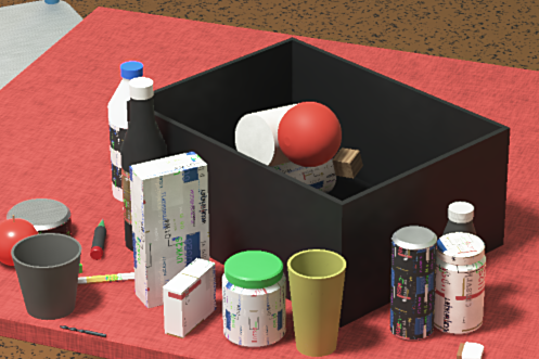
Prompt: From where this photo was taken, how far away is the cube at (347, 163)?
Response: 2.71 meters

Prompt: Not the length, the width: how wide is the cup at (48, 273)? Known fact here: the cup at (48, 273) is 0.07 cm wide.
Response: About 0.07 meters, going by the photo. Is 0.07 cm a typo?

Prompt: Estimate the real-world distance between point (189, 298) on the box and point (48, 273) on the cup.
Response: 0.17 meters

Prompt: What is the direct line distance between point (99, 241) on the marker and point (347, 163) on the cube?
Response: 0.35 meters

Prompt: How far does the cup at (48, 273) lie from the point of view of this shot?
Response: 2.46 meters

